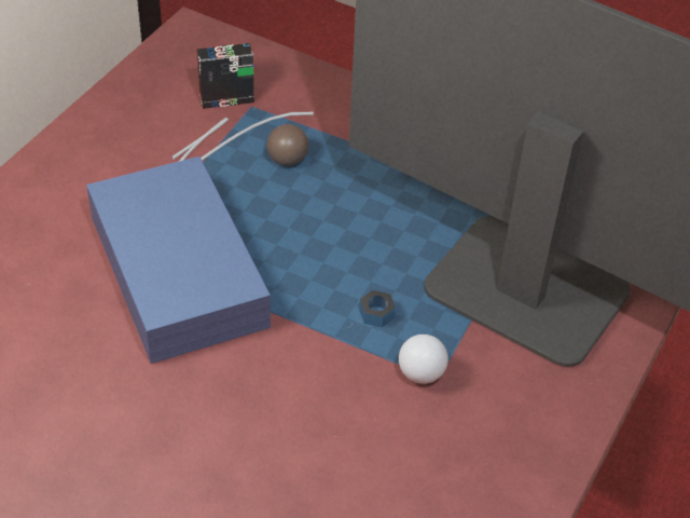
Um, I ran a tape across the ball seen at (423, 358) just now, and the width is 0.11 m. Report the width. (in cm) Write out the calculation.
Actual size ≈ 11.0 cm, as given
No estimate is needed, so the answer is 11.0 cm.
